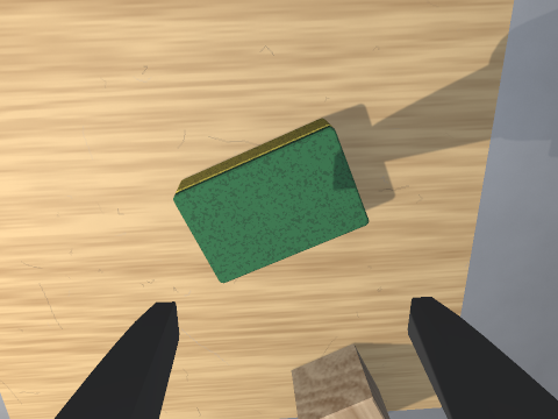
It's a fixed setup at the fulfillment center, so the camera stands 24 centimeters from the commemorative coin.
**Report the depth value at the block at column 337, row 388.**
28.4 centimeters

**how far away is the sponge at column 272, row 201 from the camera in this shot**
23.3 centimeters

